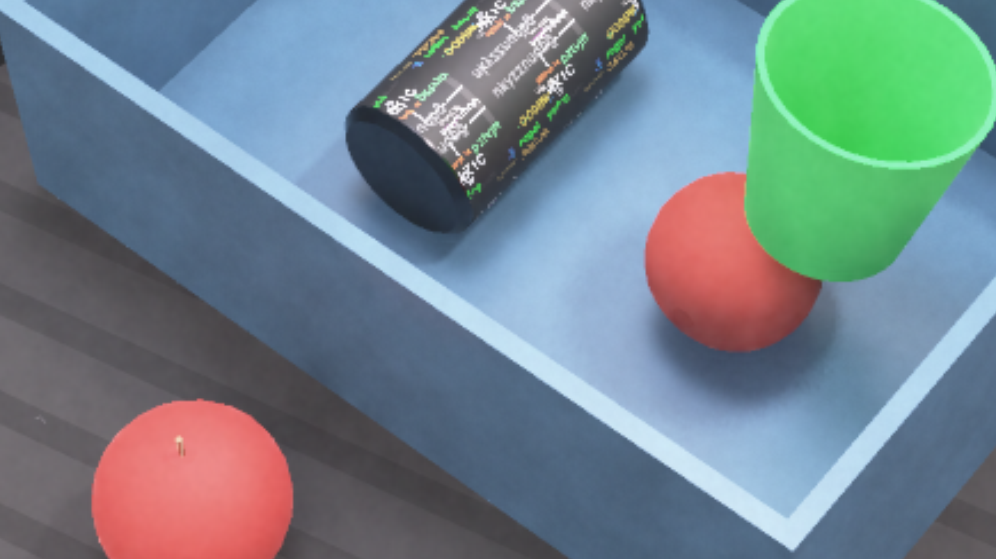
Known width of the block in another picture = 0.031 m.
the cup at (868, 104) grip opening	0.08 m
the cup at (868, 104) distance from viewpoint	1.25 m
